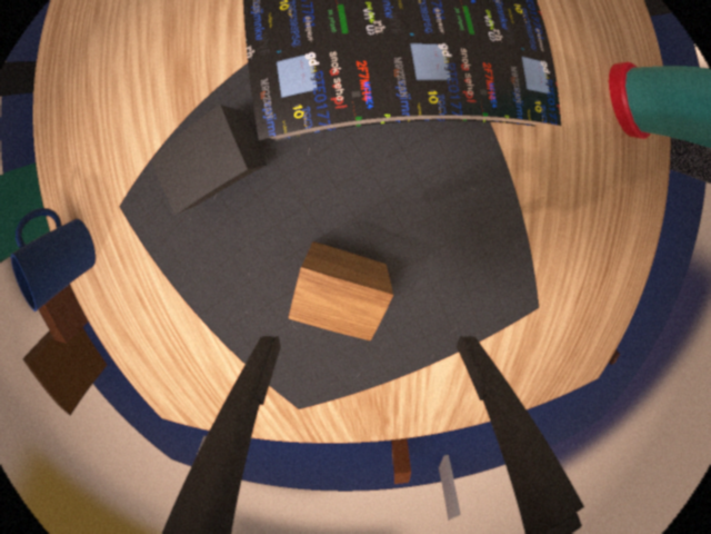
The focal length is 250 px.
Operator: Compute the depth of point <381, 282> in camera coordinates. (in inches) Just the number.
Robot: 6.9
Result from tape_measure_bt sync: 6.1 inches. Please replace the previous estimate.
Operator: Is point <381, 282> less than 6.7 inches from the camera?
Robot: yes
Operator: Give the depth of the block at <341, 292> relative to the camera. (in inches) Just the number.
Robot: 5.7
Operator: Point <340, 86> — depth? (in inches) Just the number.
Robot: 4.1
